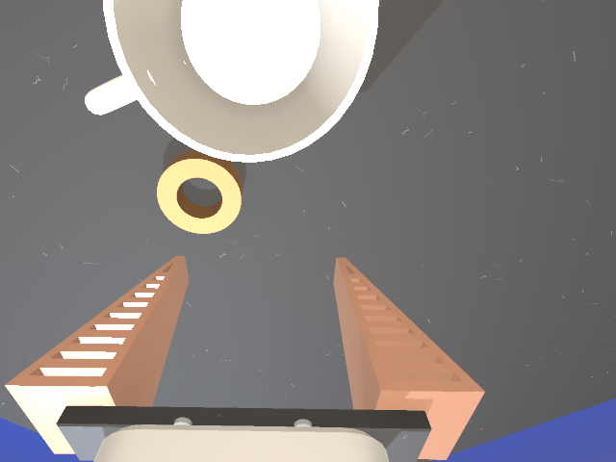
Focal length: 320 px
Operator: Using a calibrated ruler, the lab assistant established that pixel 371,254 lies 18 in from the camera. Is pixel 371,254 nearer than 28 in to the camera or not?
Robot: yep
